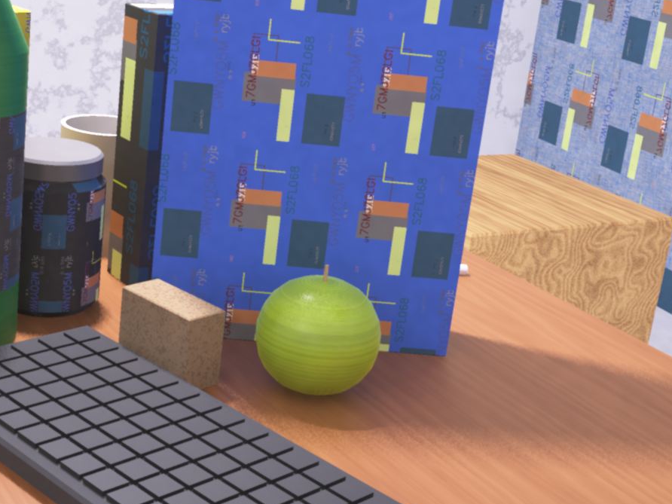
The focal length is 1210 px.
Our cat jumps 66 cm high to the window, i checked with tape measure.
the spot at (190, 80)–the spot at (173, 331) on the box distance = 15.9 cm
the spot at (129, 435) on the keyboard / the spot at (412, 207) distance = 26 cm
